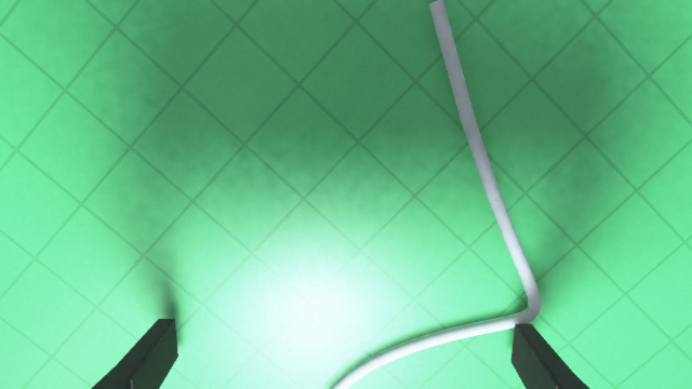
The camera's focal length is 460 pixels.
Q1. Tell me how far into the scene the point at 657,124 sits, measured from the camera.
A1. 140mm

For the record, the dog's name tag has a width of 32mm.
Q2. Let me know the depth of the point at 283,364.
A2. 155mm

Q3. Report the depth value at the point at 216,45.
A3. 134mm

